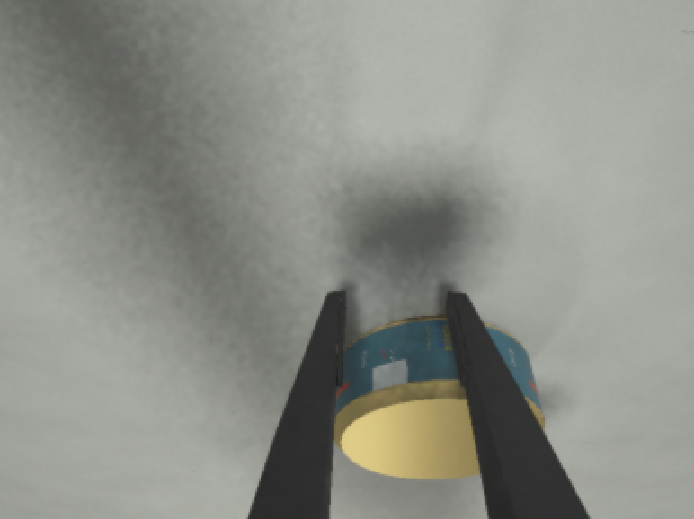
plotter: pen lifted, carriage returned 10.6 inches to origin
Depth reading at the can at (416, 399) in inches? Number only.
7
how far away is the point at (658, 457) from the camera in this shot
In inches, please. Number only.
11.6
